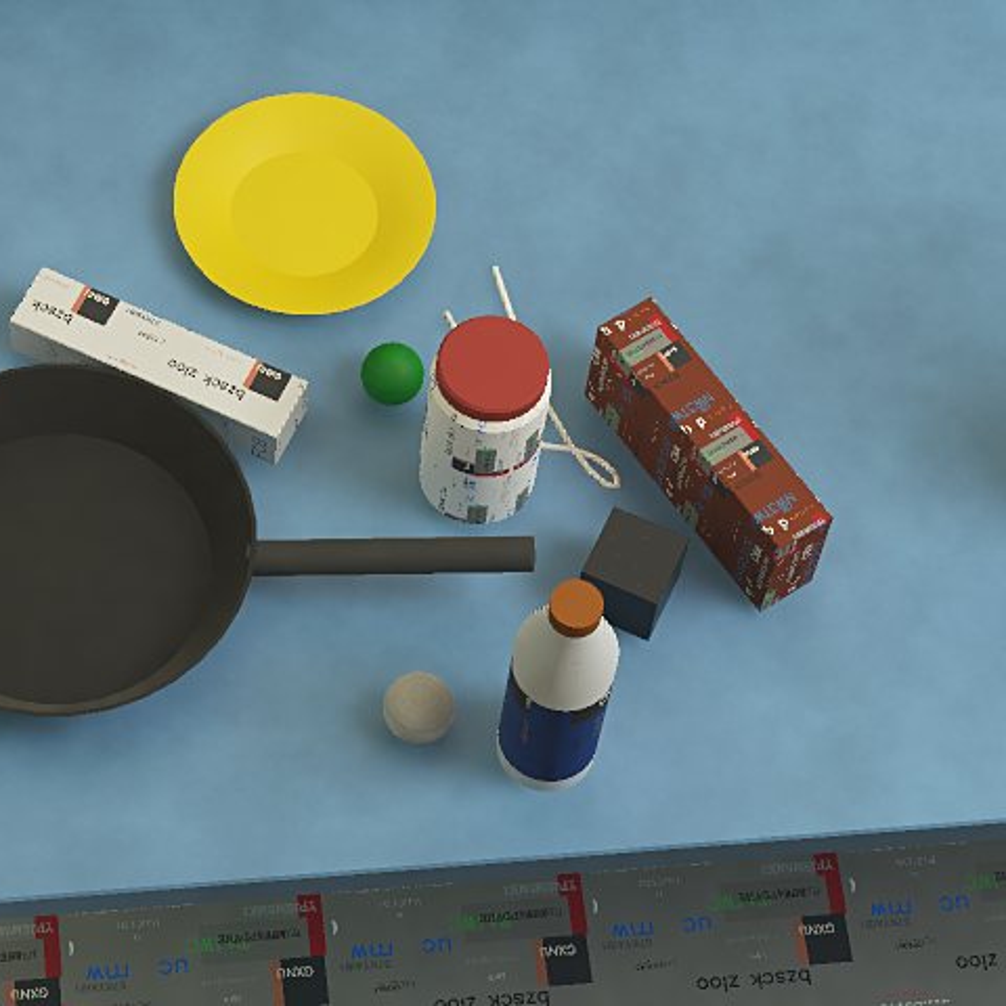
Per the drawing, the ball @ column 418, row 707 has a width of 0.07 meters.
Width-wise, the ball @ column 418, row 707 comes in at 0.07 meters.
